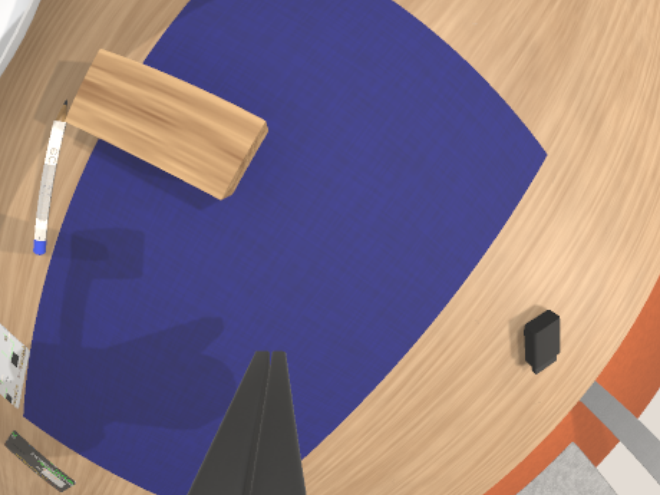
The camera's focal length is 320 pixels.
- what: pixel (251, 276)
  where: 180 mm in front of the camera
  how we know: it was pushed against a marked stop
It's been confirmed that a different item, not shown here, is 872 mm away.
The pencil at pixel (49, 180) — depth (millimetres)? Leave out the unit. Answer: 139
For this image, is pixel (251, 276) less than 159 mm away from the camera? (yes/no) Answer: no
